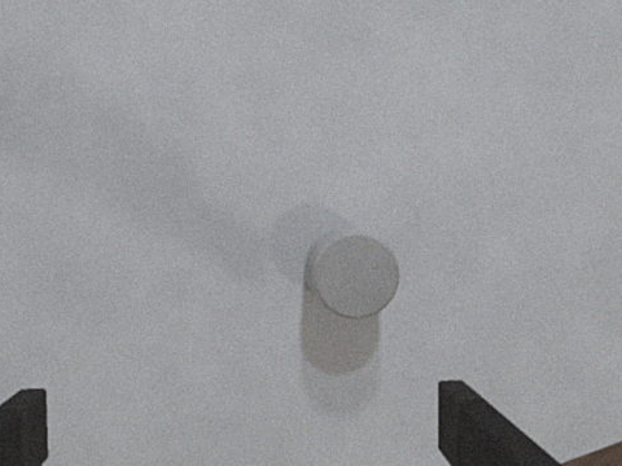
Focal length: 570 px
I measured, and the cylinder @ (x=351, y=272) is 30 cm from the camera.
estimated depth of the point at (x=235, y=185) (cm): 32.9
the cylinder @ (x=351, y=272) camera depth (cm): 30
